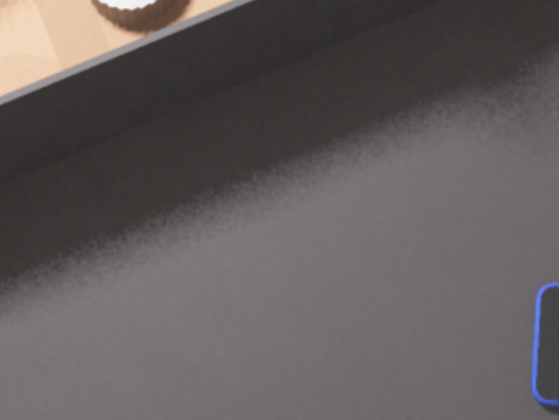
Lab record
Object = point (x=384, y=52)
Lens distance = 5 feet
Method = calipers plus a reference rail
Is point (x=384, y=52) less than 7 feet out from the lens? Yes.
